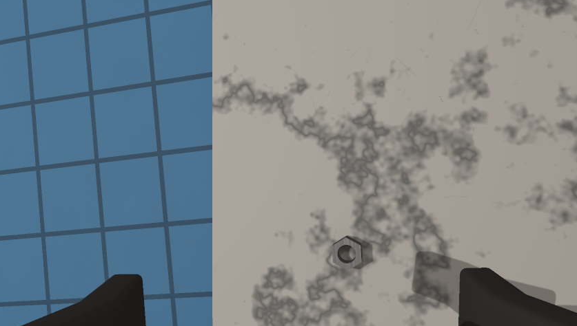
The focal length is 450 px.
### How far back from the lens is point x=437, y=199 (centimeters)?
24.8 cm.

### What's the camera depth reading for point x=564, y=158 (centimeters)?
23.5 cm.

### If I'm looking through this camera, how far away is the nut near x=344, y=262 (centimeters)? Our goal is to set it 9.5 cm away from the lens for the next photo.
25.1 cm.

